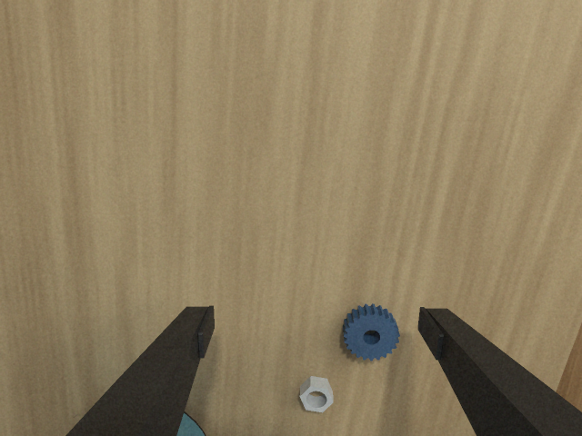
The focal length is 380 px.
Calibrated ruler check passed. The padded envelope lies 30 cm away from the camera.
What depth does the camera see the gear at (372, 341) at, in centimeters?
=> 15.8 cm
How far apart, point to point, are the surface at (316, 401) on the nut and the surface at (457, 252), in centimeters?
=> 8.9 cm
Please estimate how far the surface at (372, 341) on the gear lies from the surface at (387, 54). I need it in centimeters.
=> 11 cm
